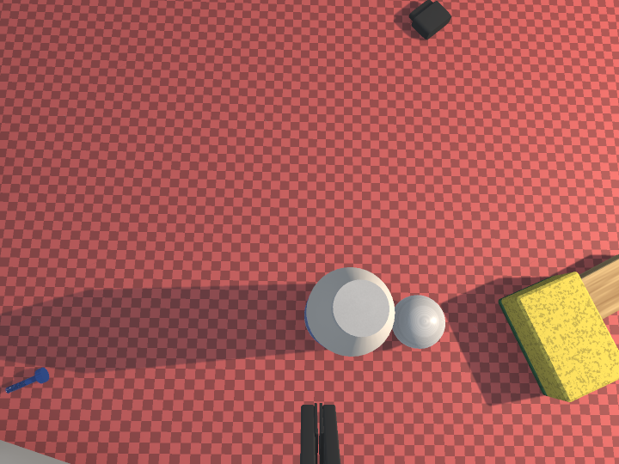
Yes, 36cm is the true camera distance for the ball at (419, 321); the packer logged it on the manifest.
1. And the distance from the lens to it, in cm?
36
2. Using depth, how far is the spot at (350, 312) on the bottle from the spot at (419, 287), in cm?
17.7
